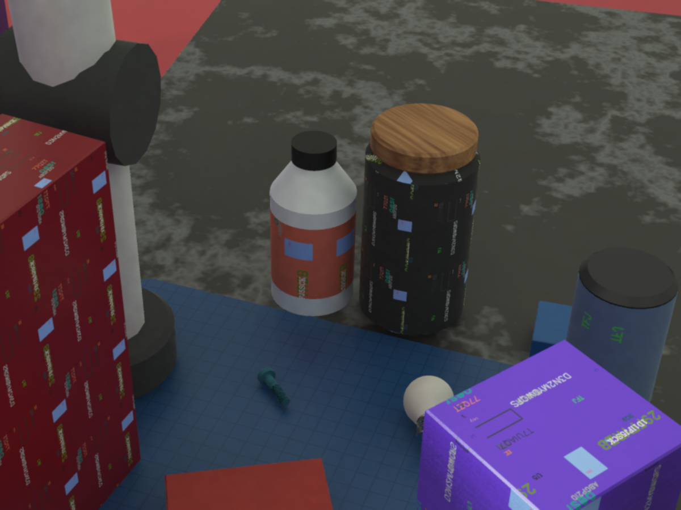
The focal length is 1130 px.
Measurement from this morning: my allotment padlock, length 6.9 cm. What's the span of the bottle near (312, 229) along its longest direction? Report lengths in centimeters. 13
